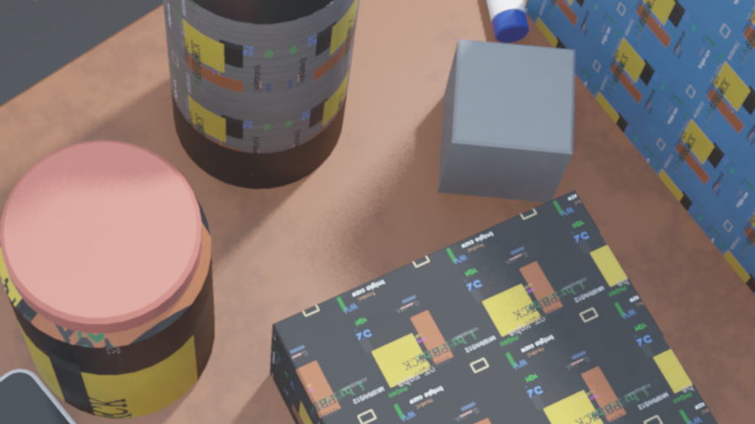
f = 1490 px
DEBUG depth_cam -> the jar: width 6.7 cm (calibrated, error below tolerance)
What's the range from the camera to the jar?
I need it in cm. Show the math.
Physical size: about 6.7 cm (your figure)
Endpoints: (14, 311), (210, 246)
Size in pixels = sqrt((210 - 14)^2 + (311 - 246)^2) = 206 px
Distance = focal length * physical size / size in pixels = 1490 * 6.7 / 206 = 48.5 cm
